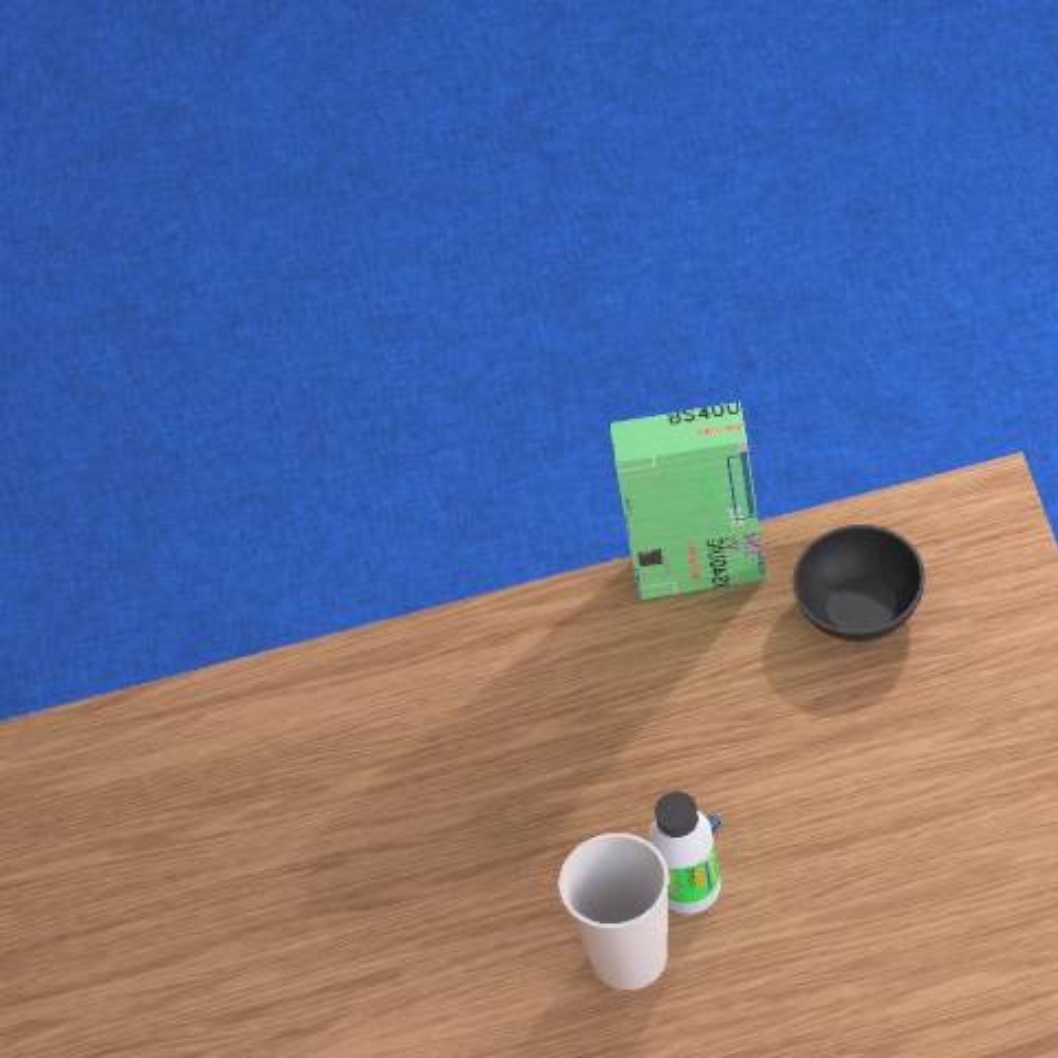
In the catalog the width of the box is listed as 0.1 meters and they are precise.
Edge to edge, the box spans 0.1 meters.
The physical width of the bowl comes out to 0.1 meters.
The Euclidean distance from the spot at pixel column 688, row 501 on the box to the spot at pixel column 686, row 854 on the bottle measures 0.3 meters.
